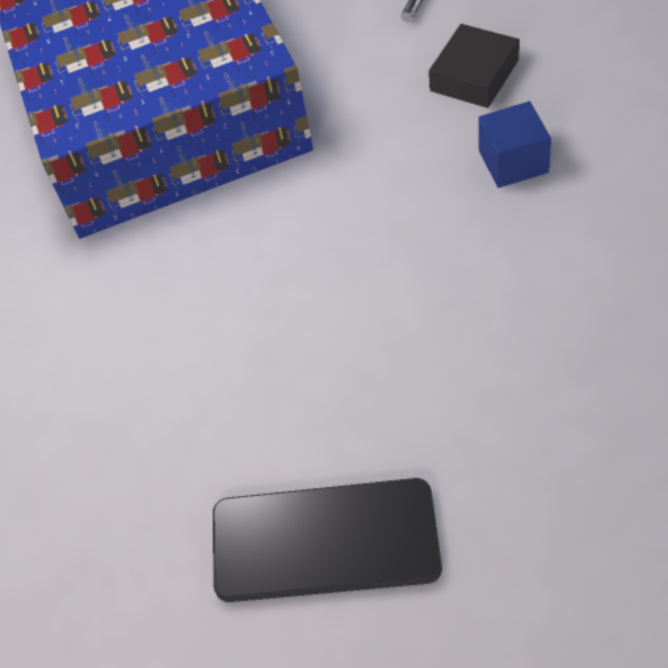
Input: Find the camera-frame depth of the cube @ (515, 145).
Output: ~86.2cm.
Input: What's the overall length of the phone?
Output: ~15cm.
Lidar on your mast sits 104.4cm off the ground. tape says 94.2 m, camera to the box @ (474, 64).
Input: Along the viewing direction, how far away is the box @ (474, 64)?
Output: It looks closer to 94.2cm, so I'd double-check that 94.2 m.
